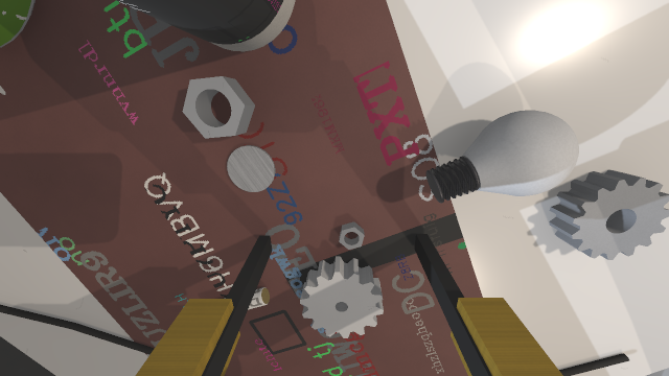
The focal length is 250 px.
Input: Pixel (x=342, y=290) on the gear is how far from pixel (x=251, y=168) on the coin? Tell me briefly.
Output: Just about 85 mm.
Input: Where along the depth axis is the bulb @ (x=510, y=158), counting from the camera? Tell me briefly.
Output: I'd estimate 95 mm.
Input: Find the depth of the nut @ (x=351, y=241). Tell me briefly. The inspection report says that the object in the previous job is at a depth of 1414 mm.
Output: Depth: 143 mm.
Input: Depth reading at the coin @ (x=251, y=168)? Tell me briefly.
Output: Depth: 133 mm.
